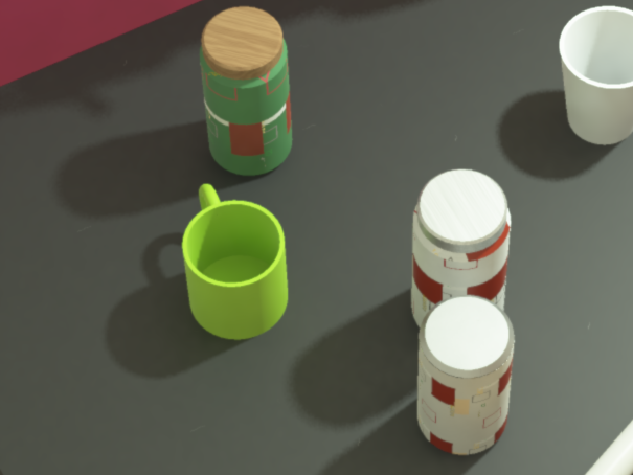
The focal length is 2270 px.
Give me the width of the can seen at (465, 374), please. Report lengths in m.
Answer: 0.06
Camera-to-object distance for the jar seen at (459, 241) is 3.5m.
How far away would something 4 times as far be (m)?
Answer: 14
